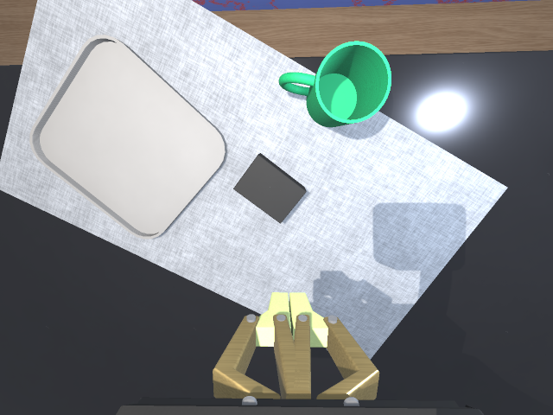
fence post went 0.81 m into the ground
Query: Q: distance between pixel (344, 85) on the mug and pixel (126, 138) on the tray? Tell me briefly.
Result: From pixel (344, 85) on the mug to pixel (126, 138) on the tray it is 0.309 m.
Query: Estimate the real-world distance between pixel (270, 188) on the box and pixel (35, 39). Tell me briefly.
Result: The 3D distance between pixel (270, 188) on the box and pixel (35, 39) comes to 0.364 m.
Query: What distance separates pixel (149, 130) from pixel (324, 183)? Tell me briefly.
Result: Taking depth into account, pixel (149, 130) and pixel (324, 183) are 0.26 m apart.
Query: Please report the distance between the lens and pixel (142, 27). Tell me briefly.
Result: Pixel (142, 27) has a depth from the camera of 0.331 m.
